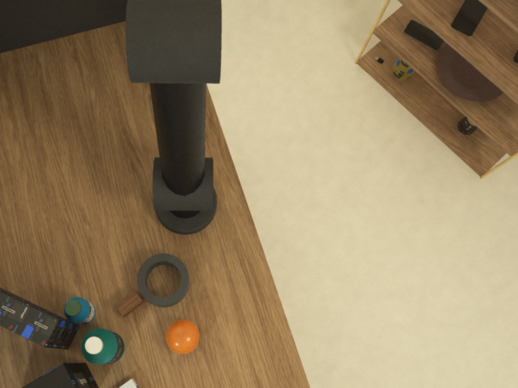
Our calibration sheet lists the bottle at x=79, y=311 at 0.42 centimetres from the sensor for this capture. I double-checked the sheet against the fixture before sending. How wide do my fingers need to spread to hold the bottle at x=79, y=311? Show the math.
0.42 centimetres can't be right, so I'll go by the picture.
Distance ≈ 112.3 cm
Opposite edges: (74, 322), (85, 299)
Size in pixels = √((85 - 74)² + (322 - 299)²) = 25 px
Focal length ≈ 560 px
True size = distance × size in pixels / focal length = 112.3 × 25 / 560 = 5.0 cm
